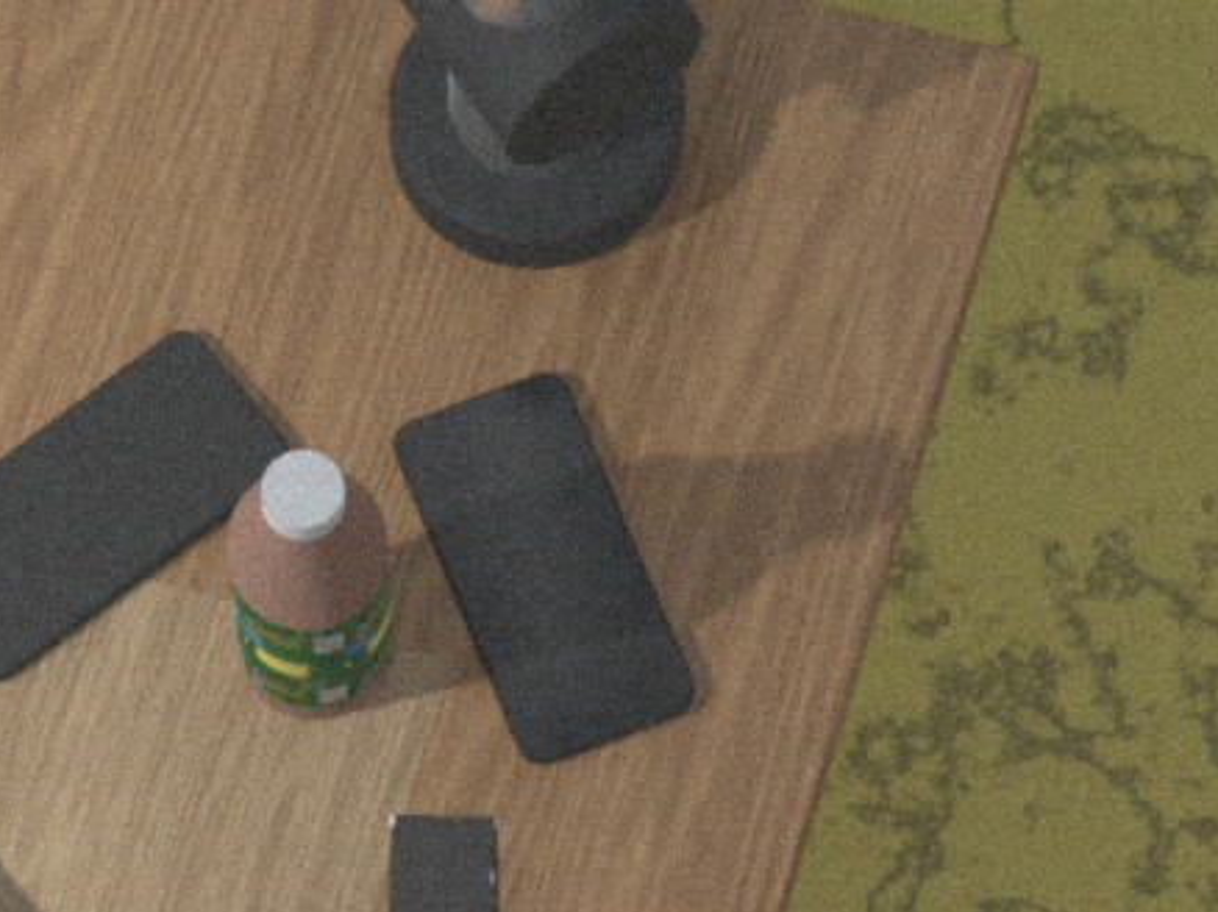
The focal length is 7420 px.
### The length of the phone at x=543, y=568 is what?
0.15 m.

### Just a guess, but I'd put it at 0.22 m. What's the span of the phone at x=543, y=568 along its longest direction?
0.15 m.

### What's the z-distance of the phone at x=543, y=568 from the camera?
2.83 m.

